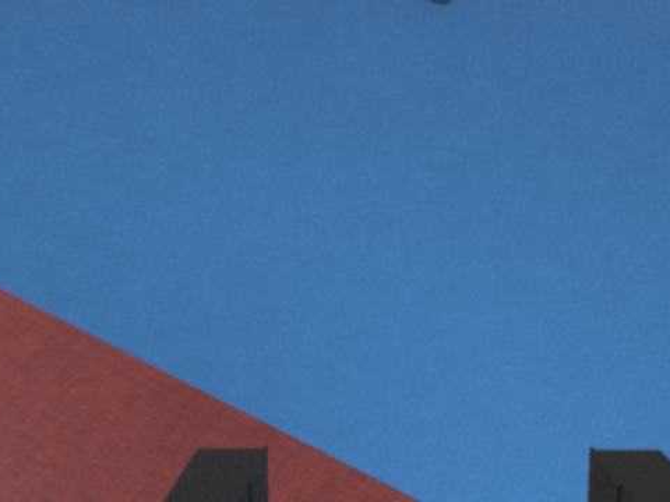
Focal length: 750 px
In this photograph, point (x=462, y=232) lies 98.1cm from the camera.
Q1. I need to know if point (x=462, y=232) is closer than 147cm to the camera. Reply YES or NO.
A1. YES

